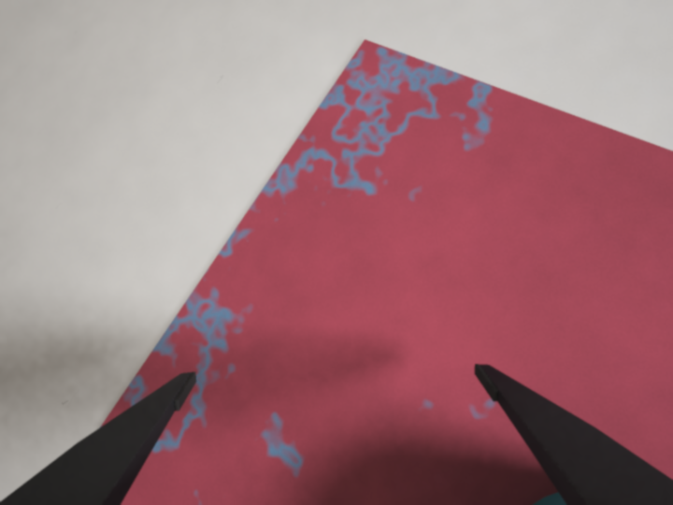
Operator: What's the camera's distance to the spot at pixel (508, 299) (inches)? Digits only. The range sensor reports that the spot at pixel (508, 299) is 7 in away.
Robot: 7
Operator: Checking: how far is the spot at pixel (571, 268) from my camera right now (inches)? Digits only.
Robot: 7
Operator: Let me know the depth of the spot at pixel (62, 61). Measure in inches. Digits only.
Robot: 12
